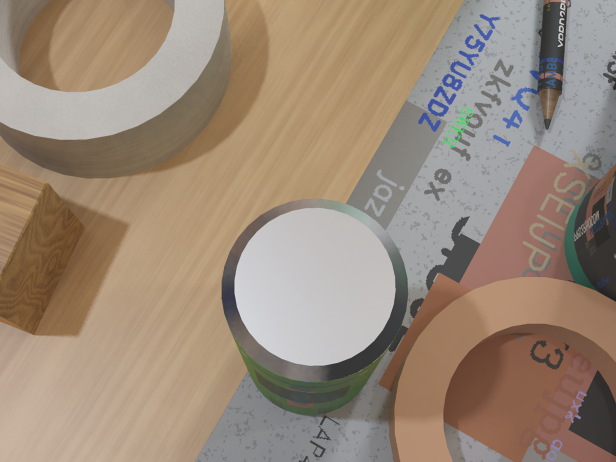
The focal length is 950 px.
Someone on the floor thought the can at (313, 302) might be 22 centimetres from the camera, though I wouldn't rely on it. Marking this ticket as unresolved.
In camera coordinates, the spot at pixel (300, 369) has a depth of 26 centimetres.
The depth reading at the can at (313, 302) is 26 centimetres.
